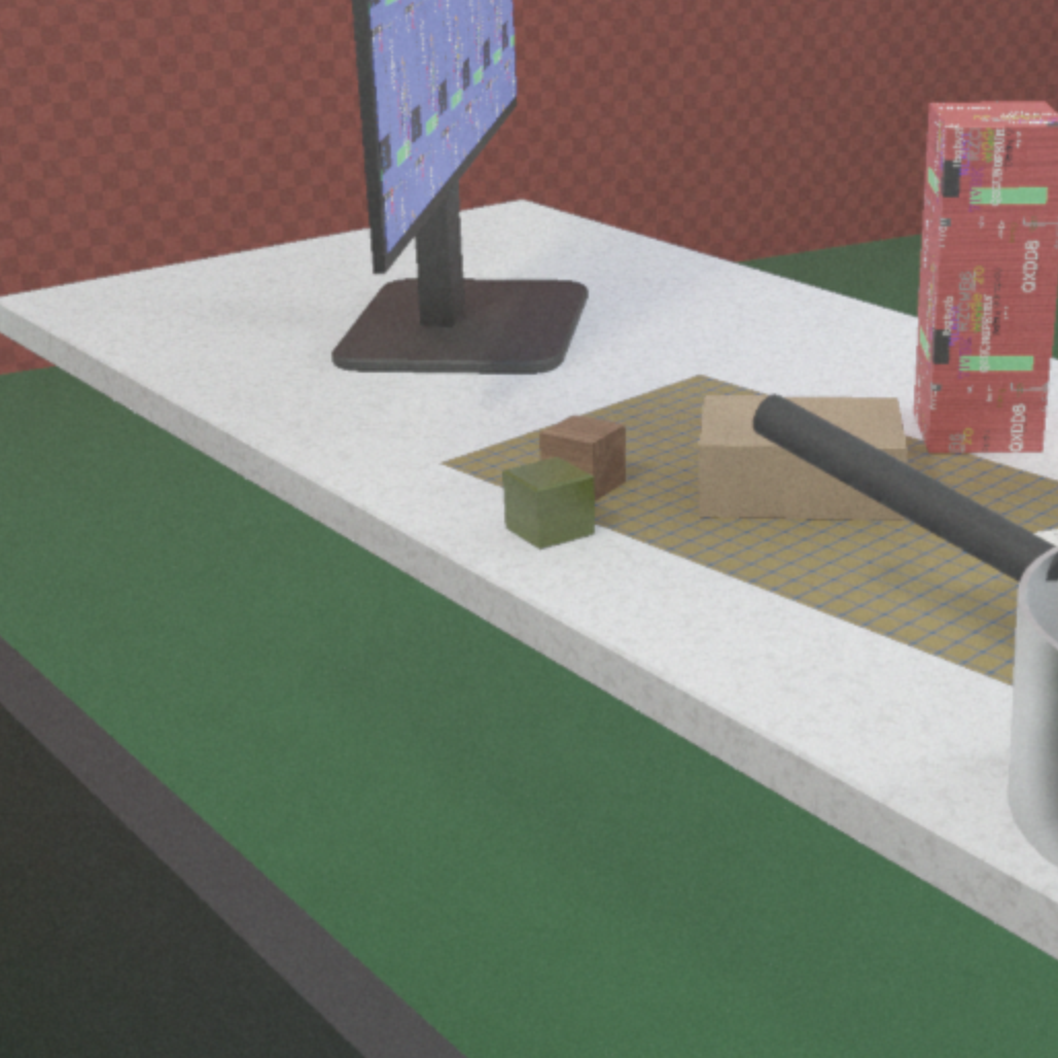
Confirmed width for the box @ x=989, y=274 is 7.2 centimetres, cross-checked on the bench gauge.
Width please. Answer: 7.2 centimetres.
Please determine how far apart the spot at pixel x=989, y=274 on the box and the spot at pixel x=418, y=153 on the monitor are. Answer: 32.6 centimetres.
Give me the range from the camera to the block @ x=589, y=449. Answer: 90.8 centimetres.
